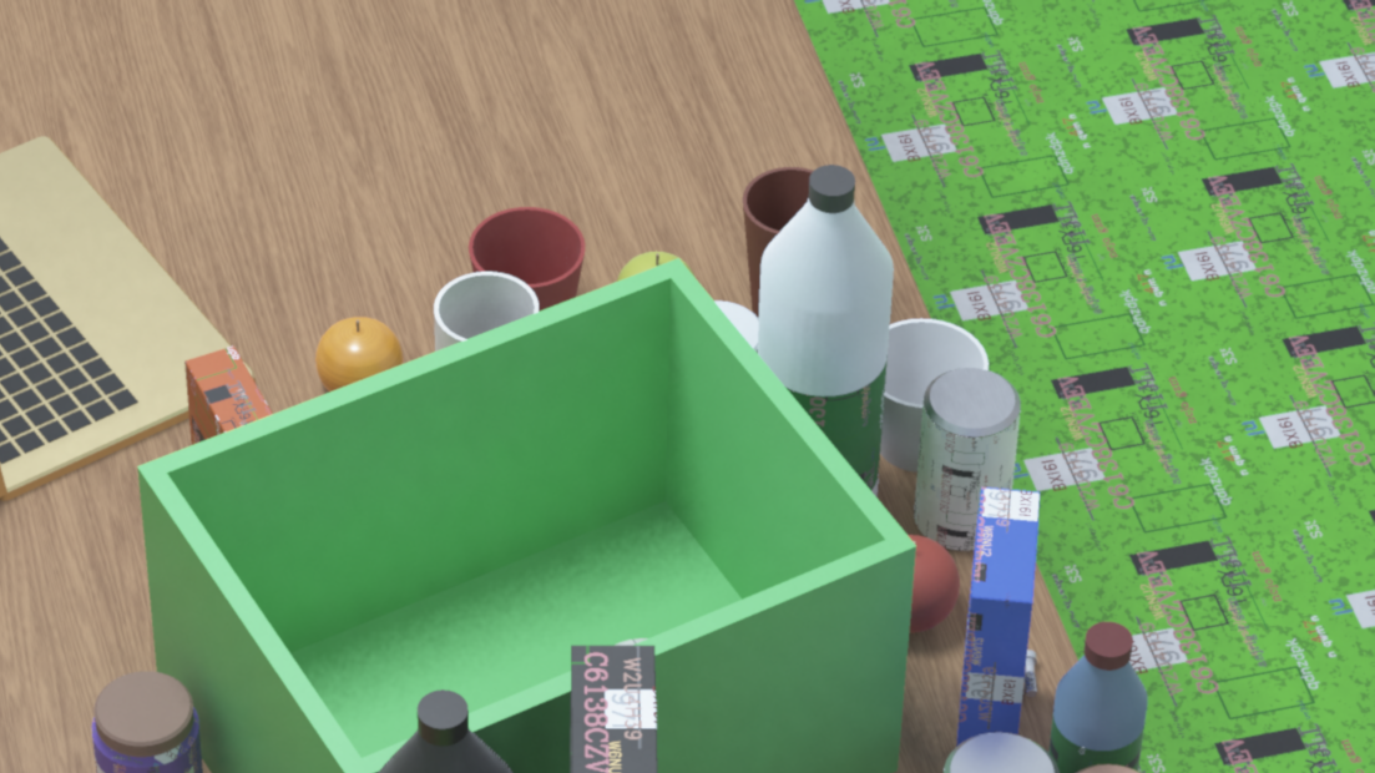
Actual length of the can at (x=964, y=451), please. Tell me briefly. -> Estimated 13 centimeters.
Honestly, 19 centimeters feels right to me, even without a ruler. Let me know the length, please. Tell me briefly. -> Approximately 13 centimeters.
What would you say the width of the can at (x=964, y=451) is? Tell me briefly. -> Maybe 7 centimeters.
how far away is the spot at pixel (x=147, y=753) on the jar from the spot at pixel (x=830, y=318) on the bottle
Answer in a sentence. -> The distance is about 53 centimeters.
